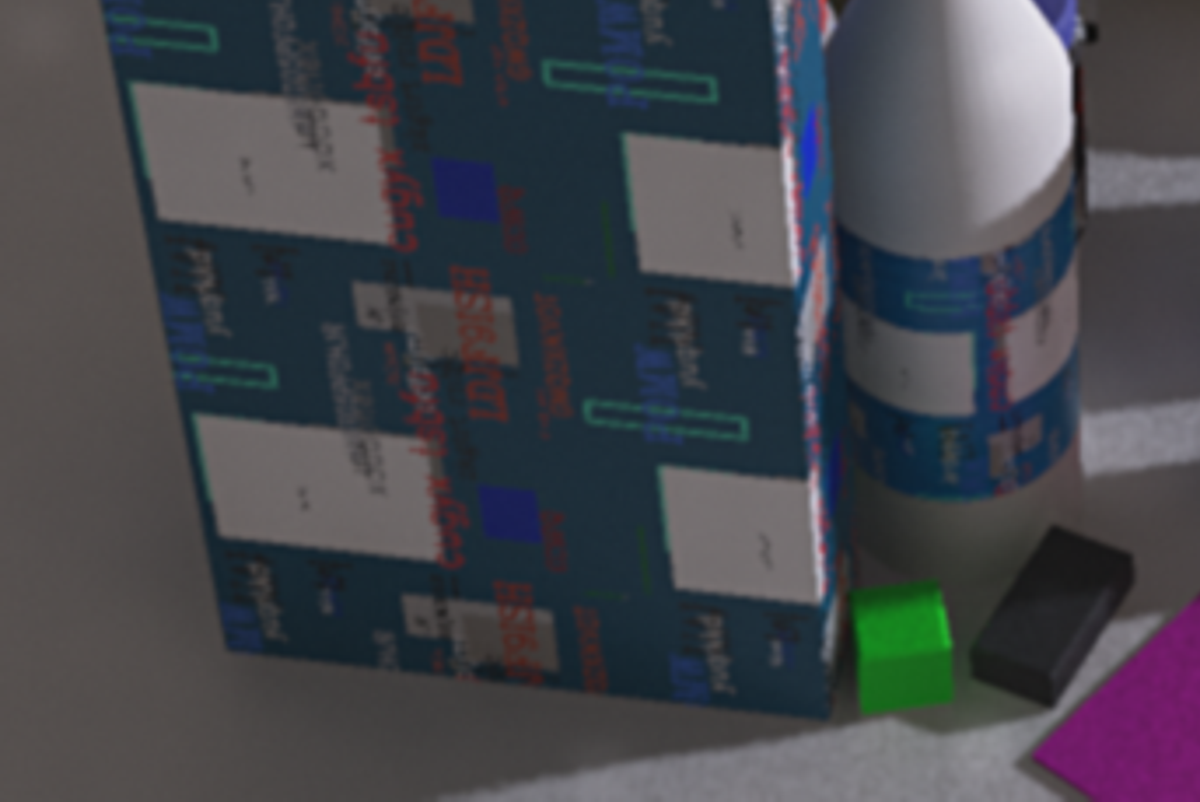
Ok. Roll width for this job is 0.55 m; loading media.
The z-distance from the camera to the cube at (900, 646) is 1.76 m.
